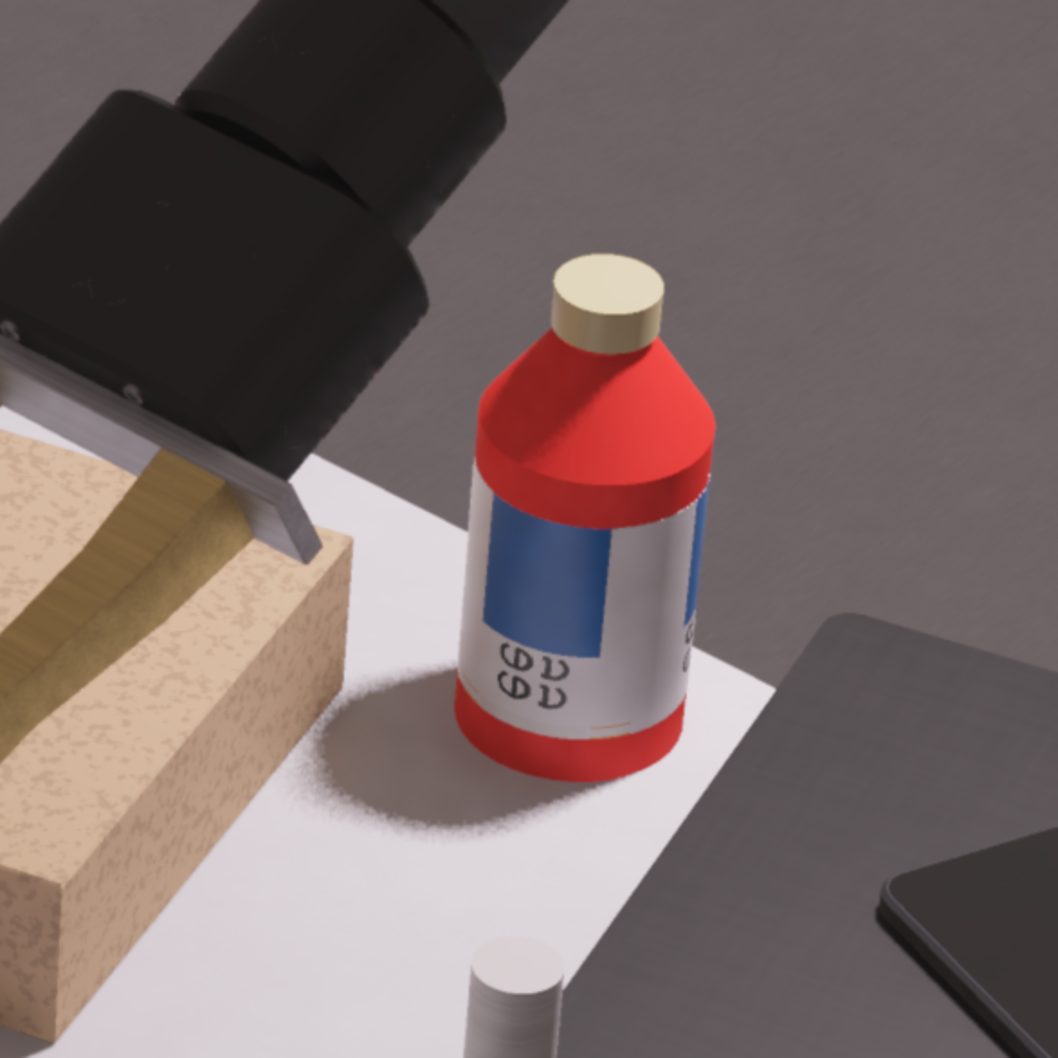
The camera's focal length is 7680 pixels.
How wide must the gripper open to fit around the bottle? ~0.07 metres.
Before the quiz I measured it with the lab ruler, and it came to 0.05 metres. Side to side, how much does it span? 0.05 metres.
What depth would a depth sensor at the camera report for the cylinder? ~1.55 metres.
